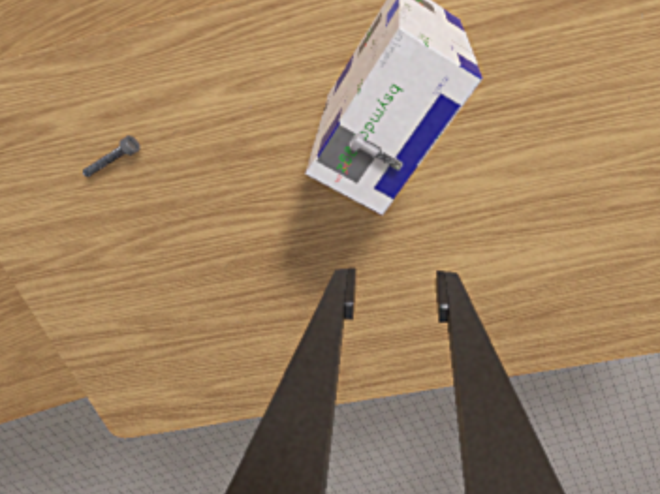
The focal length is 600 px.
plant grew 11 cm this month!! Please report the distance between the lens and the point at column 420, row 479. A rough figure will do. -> 152 cm
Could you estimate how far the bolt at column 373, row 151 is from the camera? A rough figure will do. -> 25 cm
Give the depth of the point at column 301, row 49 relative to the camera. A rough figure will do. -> 33 cm
